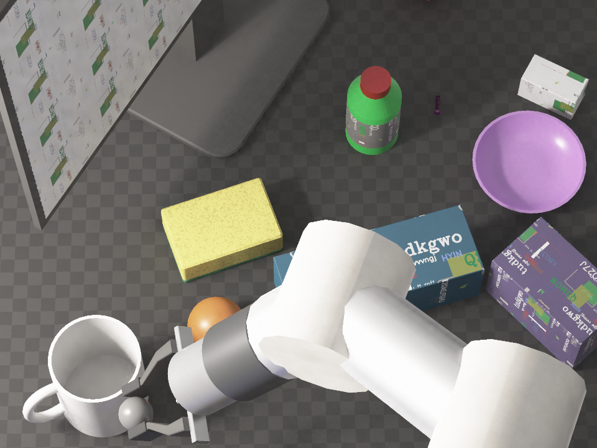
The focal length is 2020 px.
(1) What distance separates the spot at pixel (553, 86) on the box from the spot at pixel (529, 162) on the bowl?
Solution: 8 centimeters
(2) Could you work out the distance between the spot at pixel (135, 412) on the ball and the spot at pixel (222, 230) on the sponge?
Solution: 26 centimeters
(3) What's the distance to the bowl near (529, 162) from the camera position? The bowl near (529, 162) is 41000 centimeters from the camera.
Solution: That 41000 centimeters doesn't fit this picture. I'd estimate 204 centimeters.
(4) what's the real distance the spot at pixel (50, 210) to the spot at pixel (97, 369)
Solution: 18 centimeters
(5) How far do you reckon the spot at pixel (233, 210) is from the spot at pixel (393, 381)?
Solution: 50 centimeters
